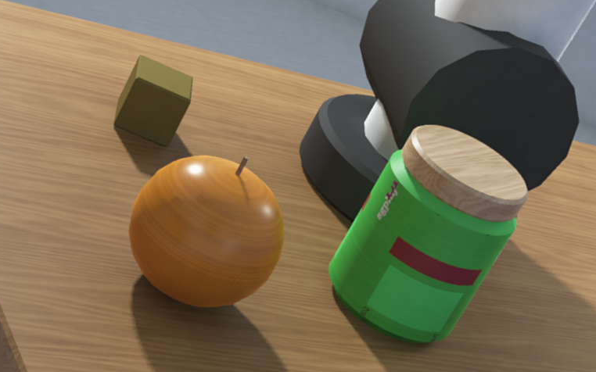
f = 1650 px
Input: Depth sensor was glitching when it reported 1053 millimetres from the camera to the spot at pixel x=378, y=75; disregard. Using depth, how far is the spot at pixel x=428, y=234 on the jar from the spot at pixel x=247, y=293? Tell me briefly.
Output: 108 millimetres
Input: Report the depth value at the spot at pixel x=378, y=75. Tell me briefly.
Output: Approximately 1007 millimetres.
